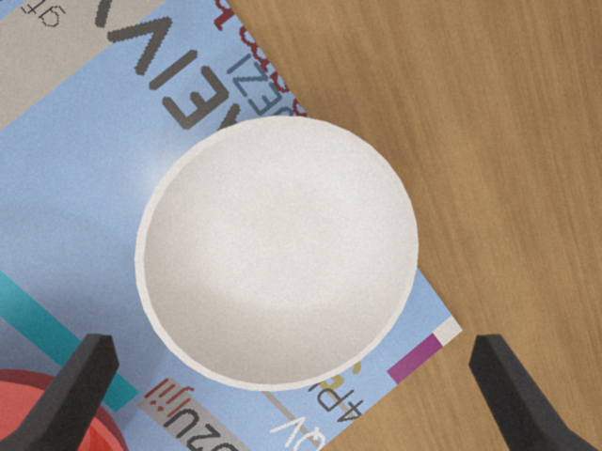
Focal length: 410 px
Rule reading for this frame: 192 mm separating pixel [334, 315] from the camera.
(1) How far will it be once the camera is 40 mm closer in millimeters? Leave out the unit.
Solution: 152
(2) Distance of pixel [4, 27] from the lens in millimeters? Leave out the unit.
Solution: 149
